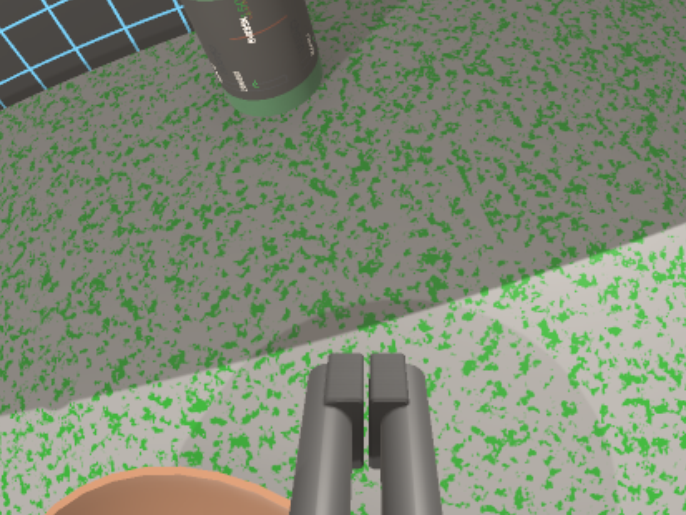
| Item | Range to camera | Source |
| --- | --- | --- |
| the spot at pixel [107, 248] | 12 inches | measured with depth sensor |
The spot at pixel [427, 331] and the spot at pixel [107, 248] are 7.4 inches apart.
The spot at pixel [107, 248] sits 12 inches from the camera.
